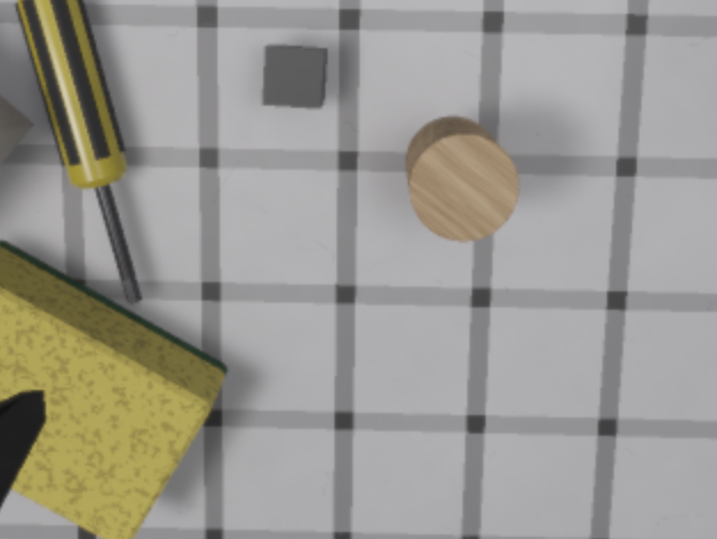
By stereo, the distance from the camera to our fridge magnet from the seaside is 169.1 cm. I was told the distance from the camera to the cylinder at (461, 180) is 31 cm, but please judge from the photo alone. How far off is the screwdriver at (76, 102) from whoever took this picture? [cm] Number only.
31.5
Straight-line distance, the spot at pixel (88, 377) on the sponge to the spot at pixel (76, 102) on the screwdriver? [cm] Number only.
10
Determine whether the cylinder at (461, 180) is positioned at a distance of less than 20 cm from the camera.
no
